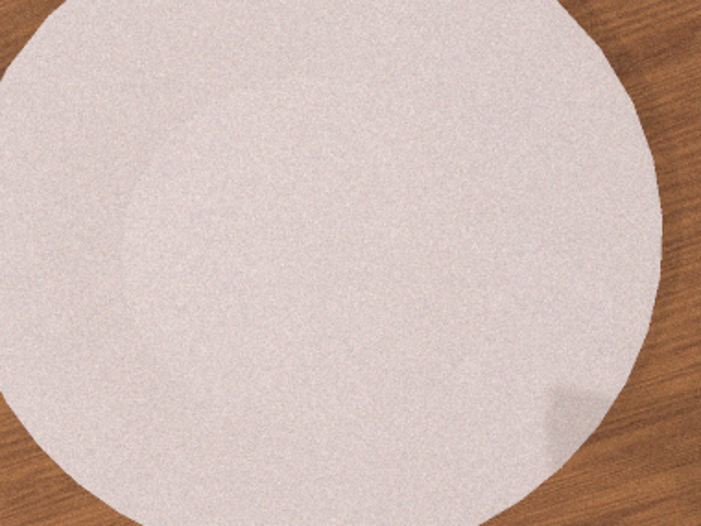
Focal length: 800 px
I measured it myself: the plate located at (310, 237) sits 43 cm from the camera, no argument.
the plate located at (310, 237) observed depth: 43 cm
